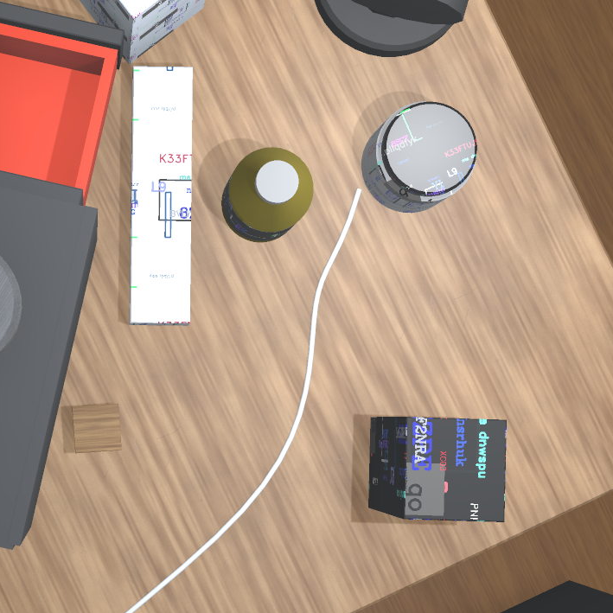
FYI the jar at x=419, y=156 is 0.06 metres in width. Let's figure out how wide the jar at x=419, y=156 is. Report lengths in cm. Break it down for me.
True size = 6.0 cm (from the question)
Answer: 6.0 cm
